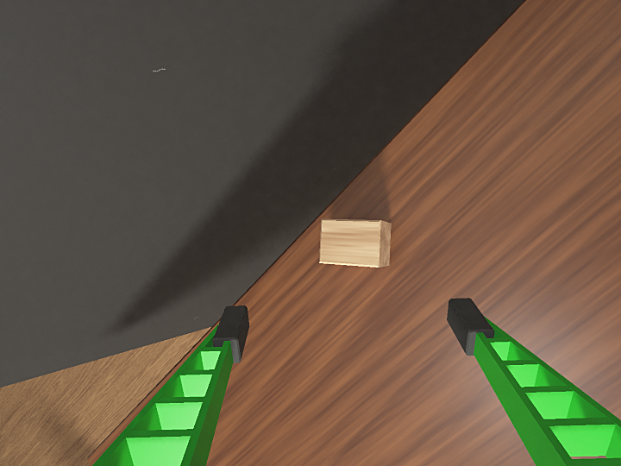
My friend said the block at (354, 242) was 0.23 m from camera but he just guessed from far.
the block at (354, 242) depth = 0.238 m.
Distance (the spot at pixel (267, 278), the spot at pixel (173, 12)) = 0.181 m.
